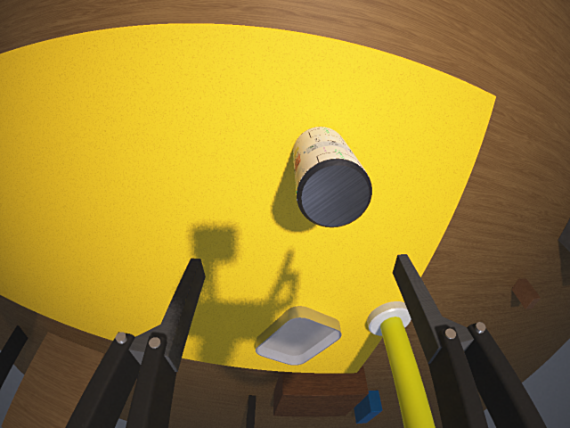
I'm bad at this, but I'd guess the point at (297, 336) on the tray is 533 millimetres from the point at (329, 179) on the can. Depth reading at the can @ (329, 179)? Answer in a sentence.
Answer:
I'd say 220 millimetres.
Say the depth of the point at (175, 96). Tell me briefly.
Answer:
Depth: 294 millimetres.
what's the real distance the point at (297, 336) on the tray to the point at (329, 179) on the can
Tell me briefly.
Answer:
Looks like 413 millimetres.
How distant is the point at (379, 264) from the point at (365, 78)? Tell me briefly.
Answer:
Around 285 millimetres, point to point.
